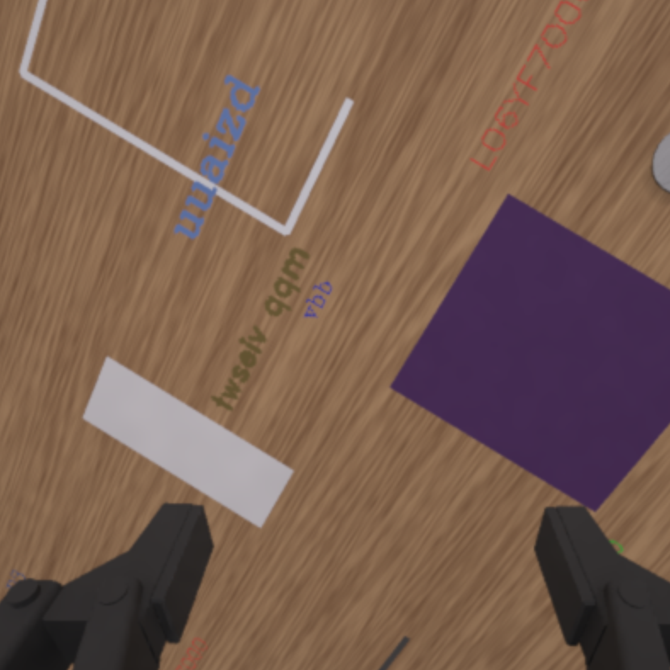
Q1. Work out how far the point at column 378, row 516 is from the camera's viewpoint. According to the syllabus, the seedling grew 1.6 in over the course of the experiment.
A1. Roughly 7.6 in

